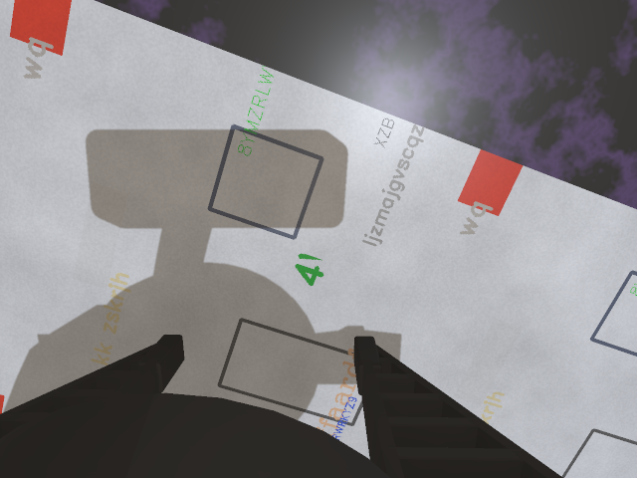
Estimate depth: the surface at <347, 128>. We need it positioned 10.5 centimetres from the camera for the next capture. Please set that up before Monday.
11.3 centimetres.
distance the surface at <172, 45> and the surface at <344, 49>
5 centimetres.
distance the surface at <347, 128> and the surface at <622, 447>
16.4 centimetres.
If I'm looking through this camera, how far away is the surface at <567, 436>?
14.3 centimetres.
